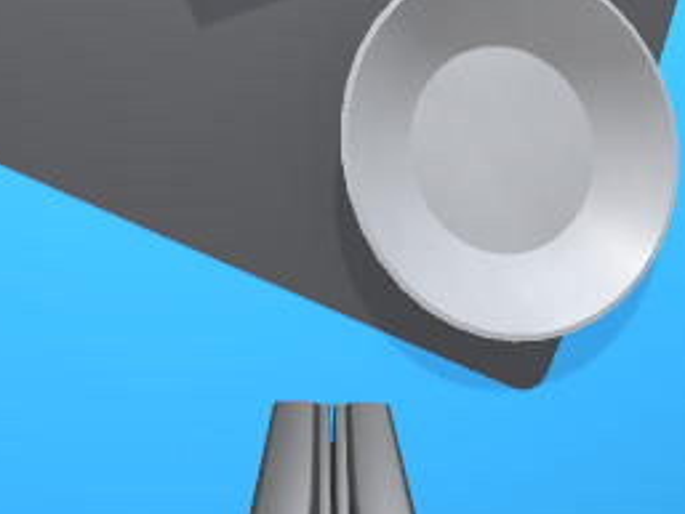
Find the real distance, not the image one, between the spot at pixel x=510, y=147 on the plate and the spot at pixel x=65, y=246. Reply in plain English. A straight line from the spot at pixel x=510, y=147 on the plate to the spot at pixel x=65, y=246 would be 20 centimetres long.
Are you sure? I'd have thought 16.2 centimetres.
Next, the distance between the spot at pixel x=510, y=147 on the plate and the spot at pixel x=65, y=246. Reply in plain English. In the real scene, the spot at pixel x=510, y=147 on the plate and the spot at pixel x=65, y=246 are separated by 20 centimetres, point to point.
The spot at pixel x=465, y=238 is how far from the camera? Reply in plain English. The depth of the spot at pixel x=465, y=238 is 34.6 centimetres.
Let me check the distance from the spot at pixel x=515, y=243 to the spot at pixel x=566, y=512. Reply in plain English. Between the spot at pixel x=515, y=243 and the spot at pixel x=566, y=512, the distance is 14.1 centimetres.
